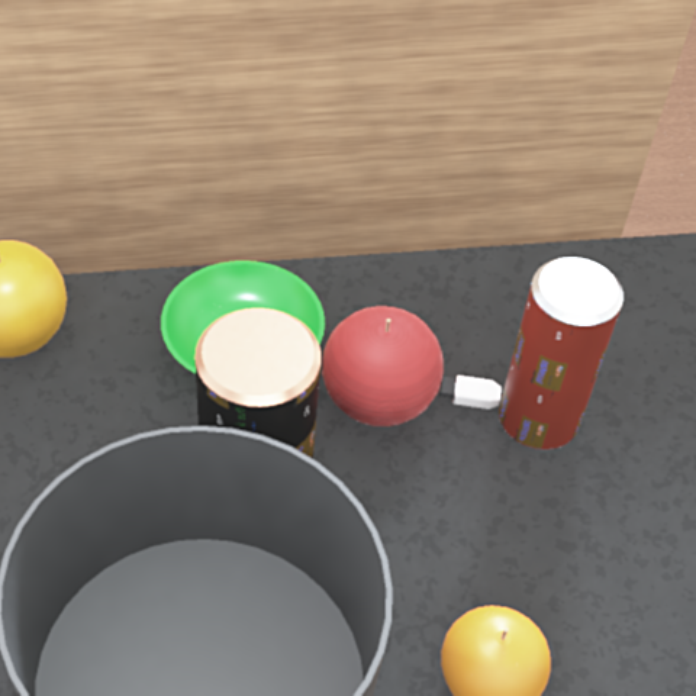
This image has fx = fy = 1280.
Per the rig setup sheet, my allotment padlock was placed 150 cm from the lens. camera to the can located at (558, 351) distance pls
75.7 cm
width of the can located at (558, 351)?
5.2 cm
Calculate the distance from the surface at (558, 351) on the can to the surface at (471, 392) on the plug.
10.5 cm
